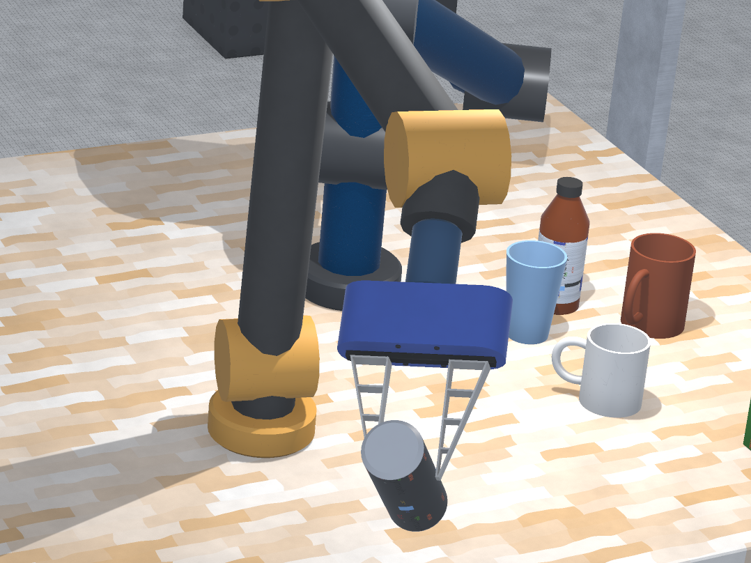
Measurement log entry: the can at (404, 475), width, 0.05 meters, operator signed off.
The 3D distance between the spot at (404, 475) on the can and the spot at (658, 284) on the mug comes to 0.9 meters.
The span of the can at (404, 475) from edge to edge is 0.05 meters.
